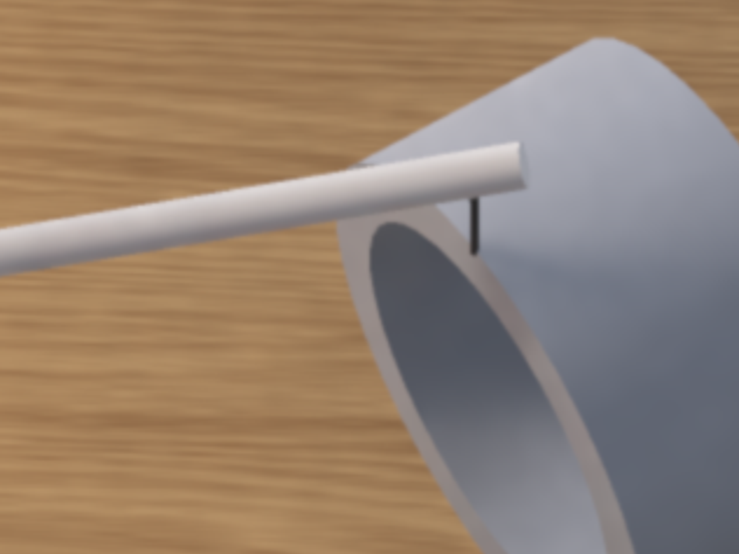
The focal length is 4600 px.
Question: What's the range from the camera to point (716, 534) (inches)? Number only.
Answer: 29.9

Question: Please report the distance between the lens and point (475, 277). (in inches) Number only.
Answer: 29.8

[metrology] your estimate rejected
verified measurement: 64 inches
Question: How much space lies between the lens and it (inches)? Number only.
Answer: 64

